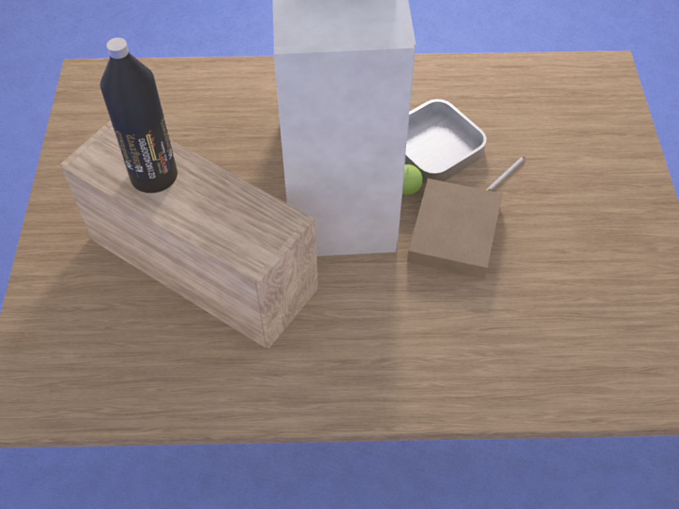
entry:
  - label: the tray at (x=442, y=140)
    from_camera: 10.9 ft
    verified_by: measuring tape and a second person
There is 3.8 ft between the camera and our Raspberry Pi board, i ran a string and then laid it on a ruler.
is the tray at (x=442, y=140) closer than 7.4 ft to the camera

no

